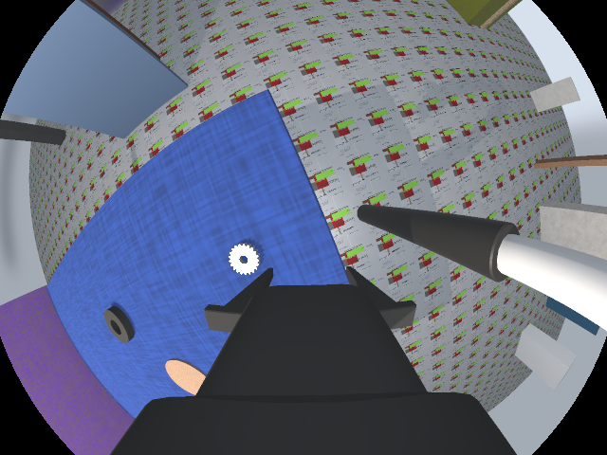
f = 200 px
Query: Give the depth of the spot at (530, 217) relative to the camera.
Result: About 944 millimeters.
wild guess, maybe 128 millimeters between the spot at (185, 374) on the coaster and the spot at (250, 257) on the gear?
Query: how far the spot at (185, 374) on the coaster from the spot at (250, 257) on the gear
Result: About 274 millimeters.
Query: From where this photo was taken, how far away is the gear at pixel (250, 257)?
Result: About 200 millimeters.
